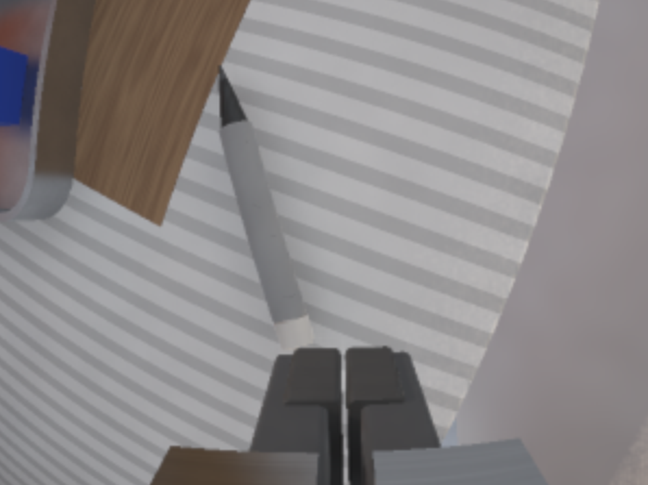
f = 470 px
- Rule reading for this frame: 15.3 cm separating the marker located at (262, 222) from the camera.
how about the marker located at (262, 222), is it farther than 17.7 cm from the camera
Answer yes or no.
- no
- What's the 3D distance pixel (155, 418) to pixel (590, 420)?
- 26.3 cm
